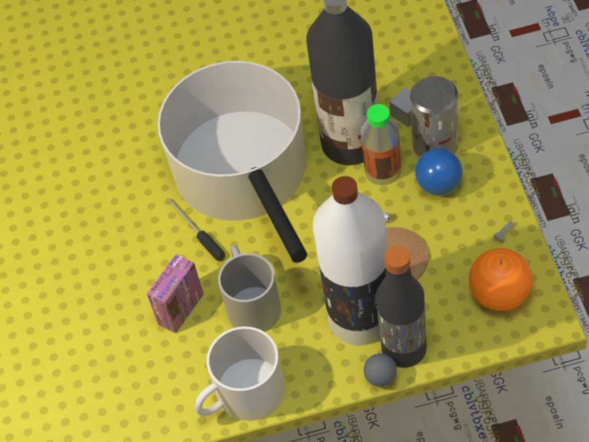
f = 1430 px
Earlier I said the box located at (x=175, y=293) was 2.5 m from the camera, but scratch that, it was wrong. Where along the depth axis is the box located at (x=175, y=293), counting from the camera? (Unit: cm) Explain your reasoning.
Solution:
Physical size ≈ 9.4 cm
Opposite edges: (156, 320), (195, 265)
Apparent size = √((195 - 156)² + (320 - 265)²) = 67 px
Distance from the camera = focal length · physical size / apparent size = 1430 · 9.4 / 67 = 200.6 cm
